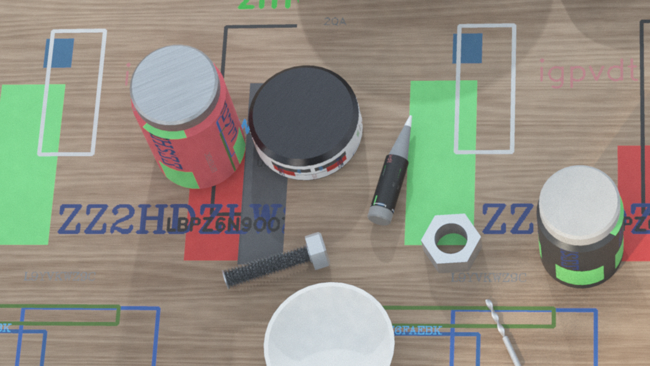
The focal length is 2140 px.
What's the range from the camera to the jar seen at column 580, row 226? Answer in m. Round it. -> Approximately 1.5 meters.
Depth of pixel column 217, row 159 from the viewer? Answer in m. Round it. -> It's roughly 1.6 meters from the lens.
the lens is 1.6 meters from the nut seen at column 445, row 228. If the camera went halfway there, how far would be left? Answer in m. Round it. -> That would be 0.8 meters.
